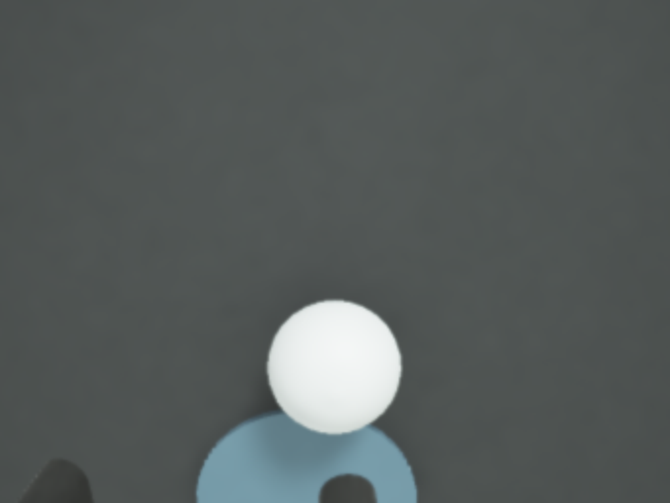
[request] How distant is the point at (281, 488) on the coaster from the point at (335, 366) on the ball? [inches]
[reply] 3.2 inches
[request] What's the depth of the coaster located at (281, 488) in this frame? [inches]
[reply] 7.8 inches
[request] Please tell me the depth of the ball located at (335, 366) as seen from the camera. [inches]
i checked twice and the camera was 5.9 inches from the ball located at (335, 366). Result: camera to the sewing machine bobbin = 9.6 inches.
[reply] 5.9 inches
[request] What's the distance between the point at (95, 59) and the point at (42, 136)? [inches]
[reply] 1.4 inches
